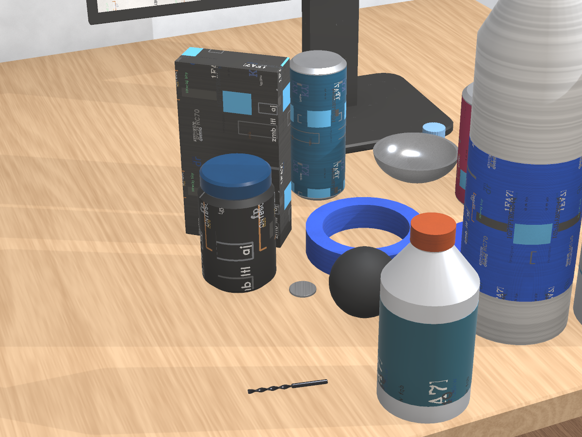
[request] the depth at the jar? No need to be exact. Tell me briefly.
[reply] Looks like 88 cm.
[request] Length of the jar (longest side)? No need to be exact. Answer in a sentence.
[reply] That's around 11 cm.
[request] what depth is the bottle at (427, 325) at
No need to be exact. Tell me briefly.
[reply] Estimated at 74 cm.
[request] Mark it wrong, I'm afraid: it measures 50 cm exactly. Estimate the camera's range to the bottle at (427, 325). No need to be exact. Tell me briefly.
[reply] From what you told me, 50 cm.
